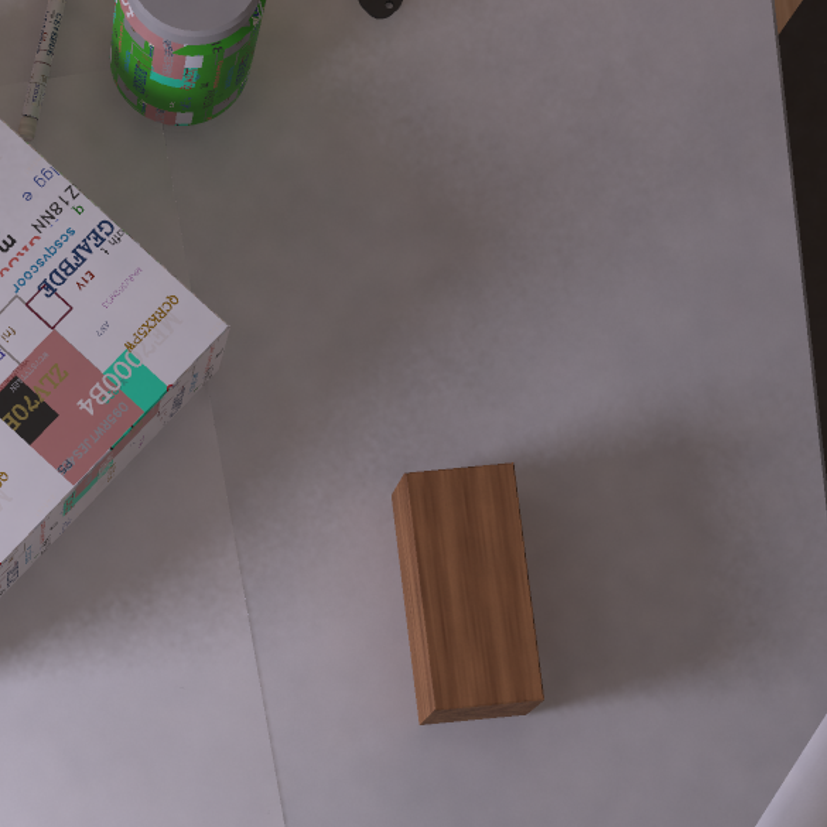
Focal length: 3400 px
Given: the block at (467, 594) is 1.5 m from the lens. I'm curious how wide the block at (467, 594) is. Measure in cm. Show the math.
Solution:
Distance from the camera ~ 150.0 cm, as given
Endpoints: (405, 601), (529, 586)
Apparent size = sqrt((529 - 405)**2 + (601 - 586)**2) = 125 px
Actual size = distance from the camera * apparent size / focal length = 150.0 * 125 / 3400 = 5.5 cm
